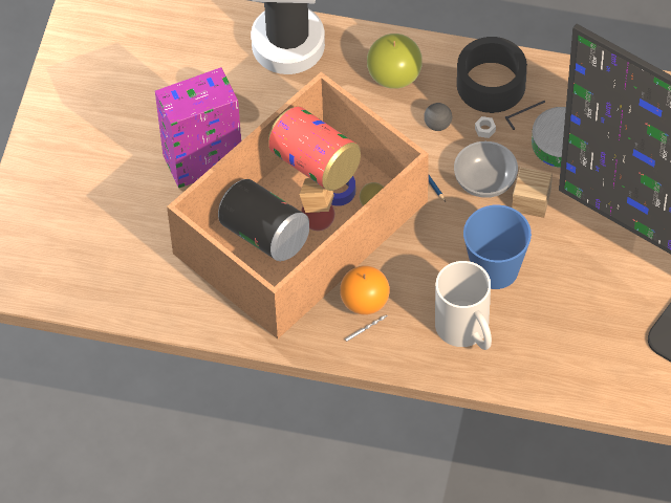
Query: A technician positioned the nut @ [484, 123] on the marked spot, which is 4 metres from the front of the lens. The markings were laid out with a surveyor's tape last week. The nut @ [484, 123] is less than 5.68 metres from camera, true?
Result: Yep.
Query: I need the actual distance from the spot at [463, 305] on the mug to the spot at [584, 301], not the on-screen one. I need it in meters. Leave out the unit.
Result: 0.16
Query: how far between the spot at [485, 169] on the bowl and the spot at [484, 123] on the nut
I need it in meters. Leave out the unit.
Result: 0.08
